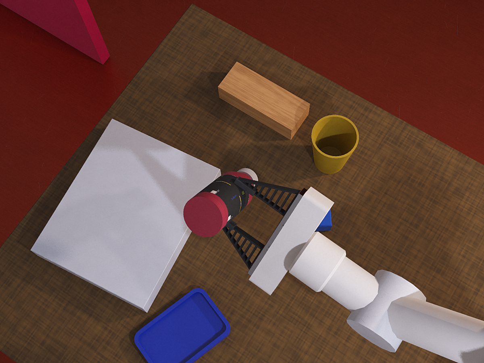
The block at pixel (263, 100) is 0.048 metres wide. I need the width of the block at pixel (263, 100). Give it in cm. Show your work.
Real span = 4.8 cm, as given
No estimate is needed, so the answer is 4.8 cm.
